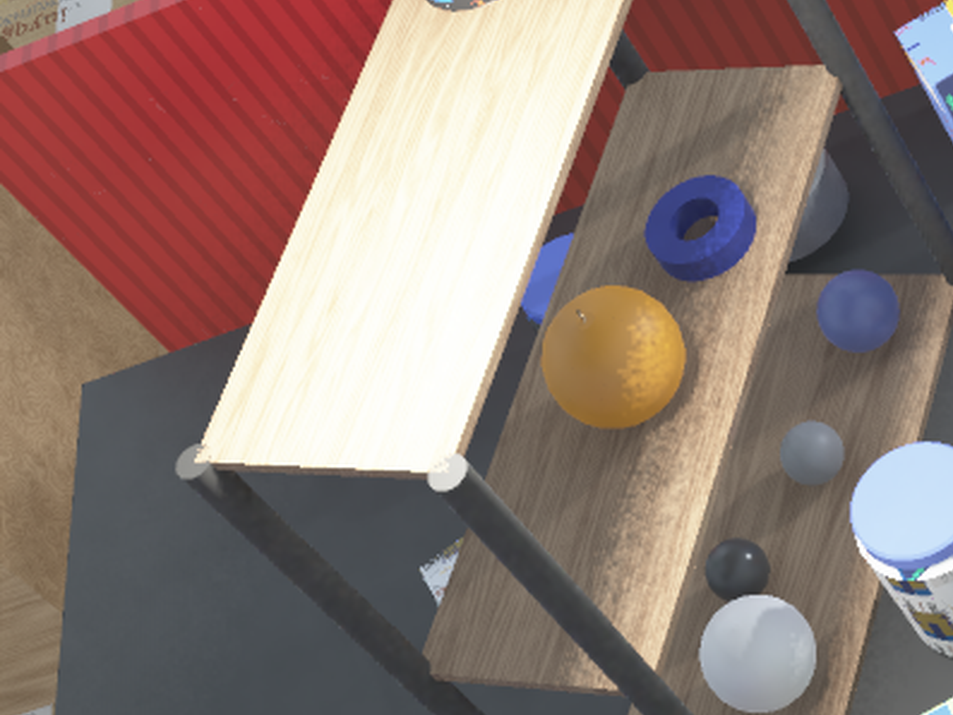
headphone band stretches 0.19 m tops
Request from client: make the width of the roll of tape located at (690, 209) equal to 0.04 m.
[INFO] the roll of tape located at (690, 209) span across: 0.07 m
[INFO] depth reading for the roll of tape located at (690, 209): 1.55 m
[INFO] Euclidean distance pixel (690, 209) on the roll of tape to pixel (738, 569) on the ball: 0.25 m
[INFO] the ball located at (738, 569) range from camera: 1.64 m
